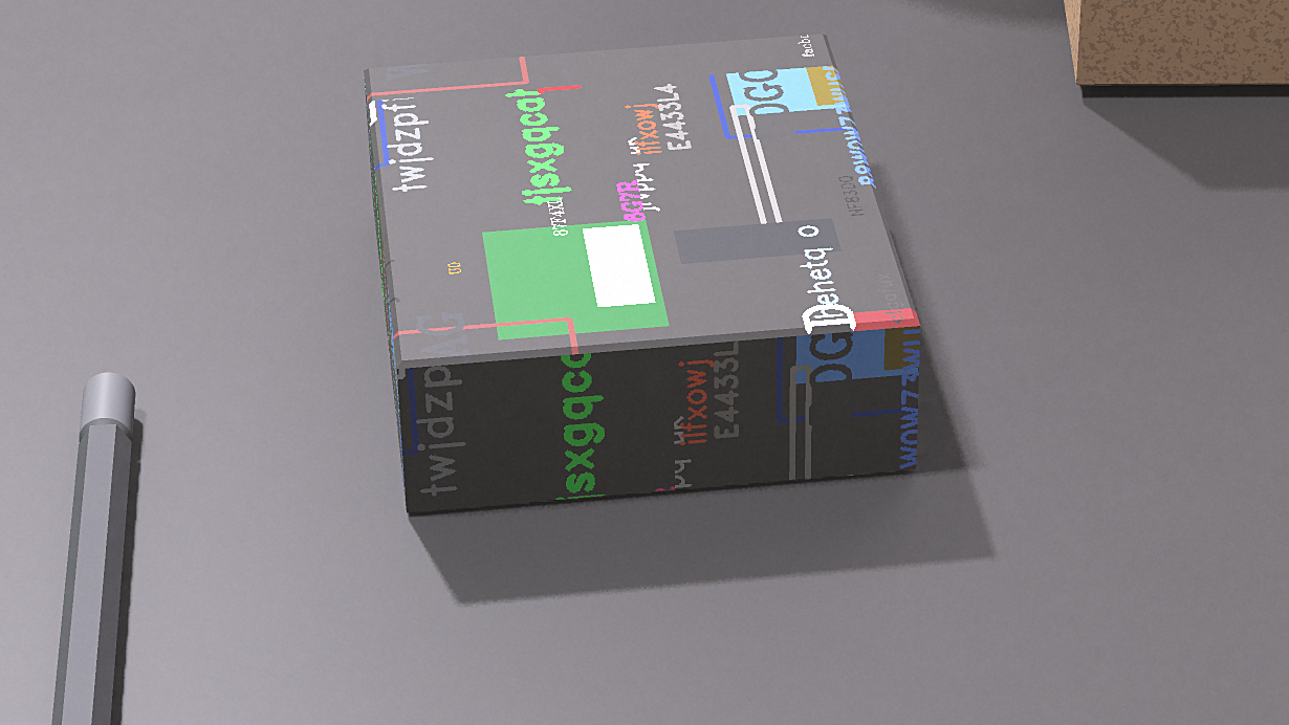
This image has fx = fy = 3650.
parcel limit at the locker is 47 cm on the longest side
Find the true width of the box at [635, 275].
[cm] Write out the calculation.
Depth ~ 52.9 cm
Endpoints: (382, 291), (894, 247)
Size in pixels = sqrt((894 - 382)**2 + (291 - 247)**2) = 514 px
Real size = depth * size in pixels / focal length = 52.9 * 514 / 3650 = 7.4 cm
